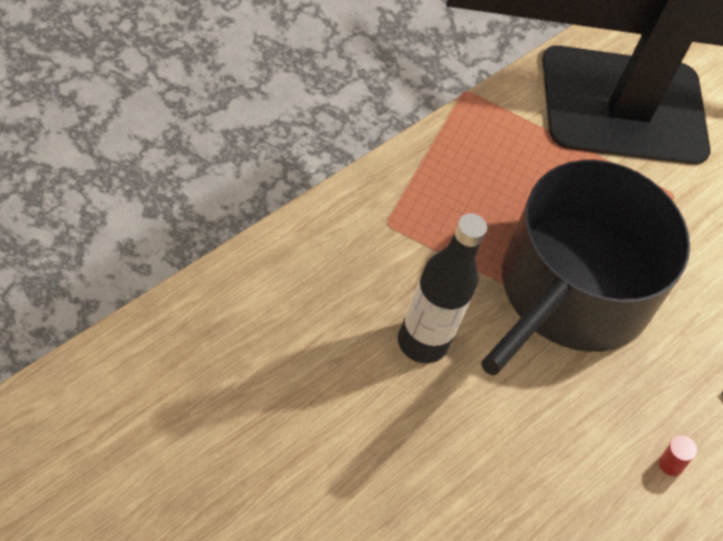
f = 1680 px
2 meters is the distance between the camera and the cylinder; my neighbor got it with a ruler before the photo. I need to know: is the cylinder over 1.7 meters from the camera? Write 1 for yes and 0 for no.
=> 1
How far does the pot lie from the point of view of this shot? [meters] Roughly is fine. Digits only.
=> 2.2
